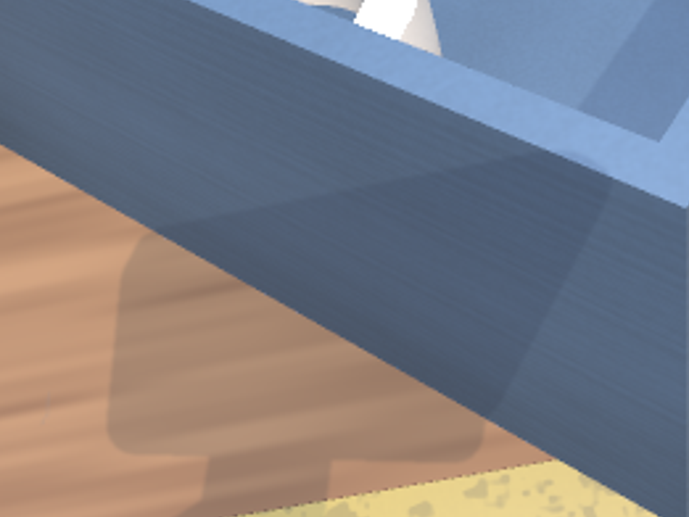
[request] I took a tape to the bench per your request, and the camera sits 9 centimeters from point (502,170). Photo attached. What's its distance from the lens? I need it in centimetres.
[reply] 9
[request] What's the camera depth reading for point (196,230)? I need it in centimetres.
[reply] 16
